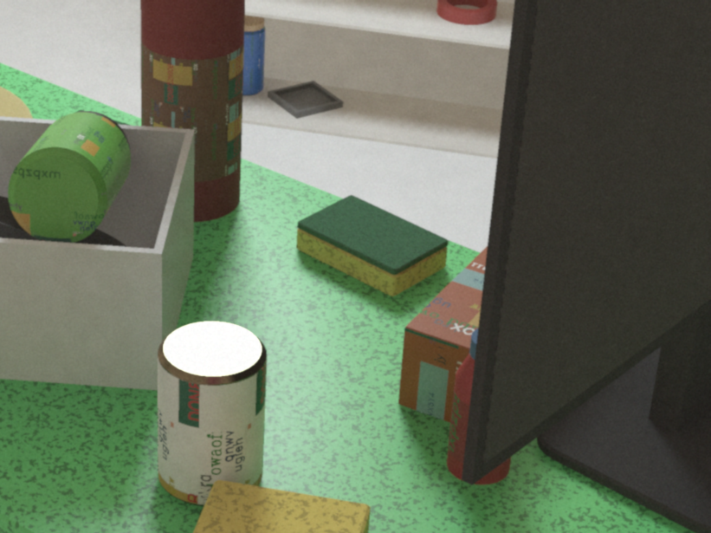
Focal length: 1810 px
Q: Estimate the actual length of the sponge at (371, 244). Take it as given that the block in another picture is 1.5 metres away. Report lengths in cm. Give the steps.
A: Distance ≈ 153.5 cm
Endpoints: (308, 215), (431, 273)
Size in pixels = sqrt((431 - 308)^2 + (273 - 215)^2) = 136 px
True size = distance * size in pixels / focal length = 153.5 * 136 / 1810 = 11.5 cm
